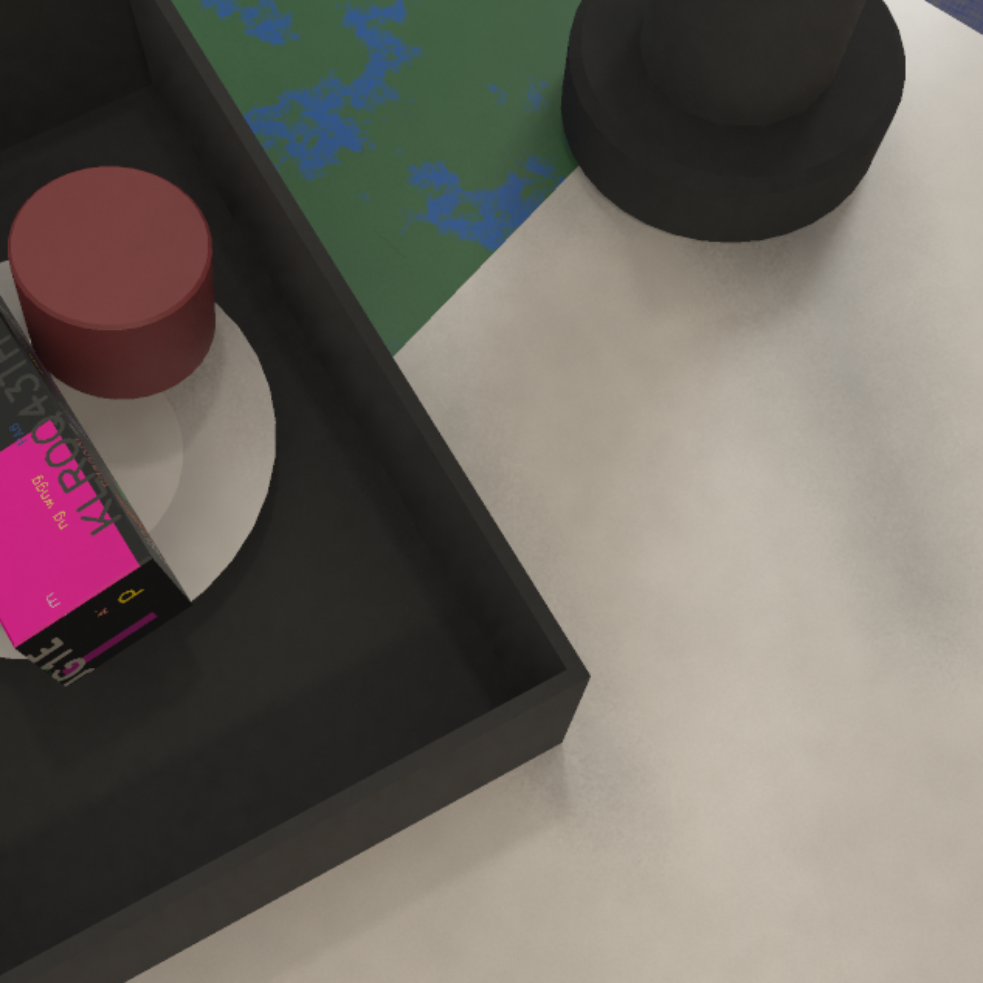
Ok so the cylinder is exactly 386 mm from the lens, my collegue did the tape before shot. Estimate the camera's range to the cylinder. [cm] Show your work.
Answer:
Depth = 38.6 cm (given)
Answer: 38.6 cm
